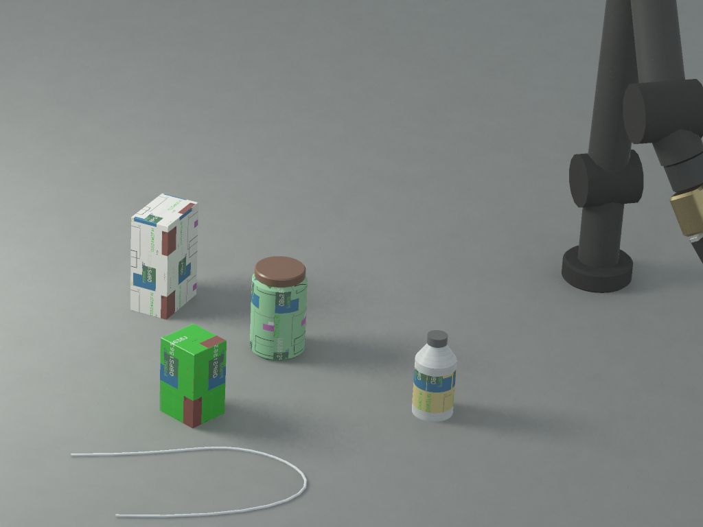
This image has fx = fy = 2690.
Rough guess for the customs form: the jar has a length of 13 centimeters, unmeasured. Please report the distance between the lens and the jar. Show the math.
True size ≈ 15.9 cm
Edges: (277, 360), (280, 256)
Size in pixels = √((280 − 277)² + (360 − 256)²) = 104 px
Depth = focal length × true size / size in pixels = 2690 × 15.9 / 104 = 411.3 cm
